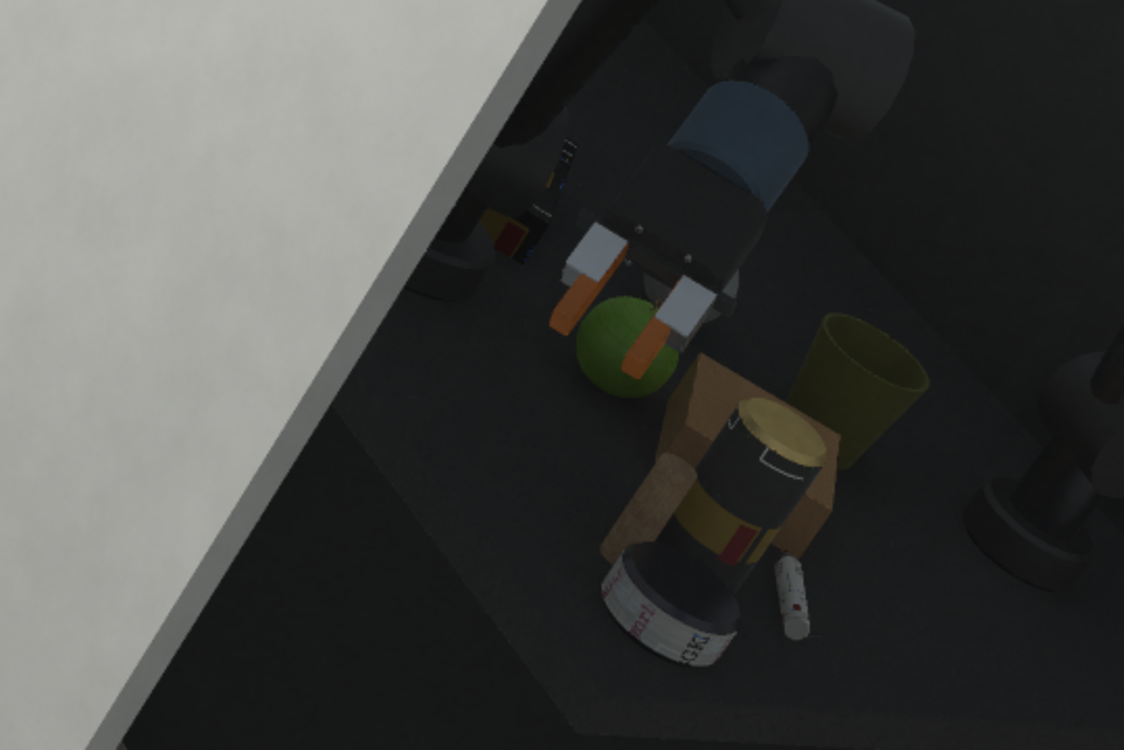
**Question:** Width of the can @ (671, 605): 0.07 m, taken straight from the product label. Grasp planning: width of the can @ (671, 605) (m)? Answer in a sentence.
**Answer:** In reality, the can @ (671, 605) is 0.07m wide.

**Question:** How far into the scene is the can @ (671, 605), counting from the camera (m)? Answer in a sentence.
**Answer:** The camera sees the can @ (671, 605) at a depth of 1.84m.

